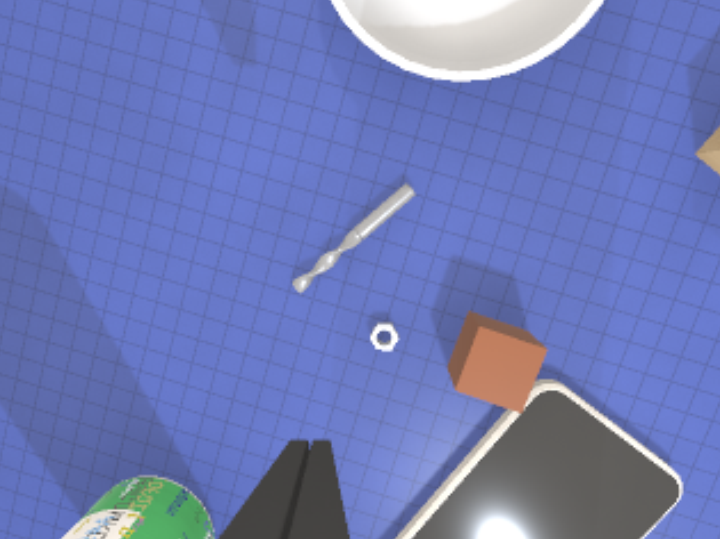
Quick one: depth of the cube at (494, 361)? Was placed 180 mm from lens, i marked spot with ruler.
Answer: 180 mm
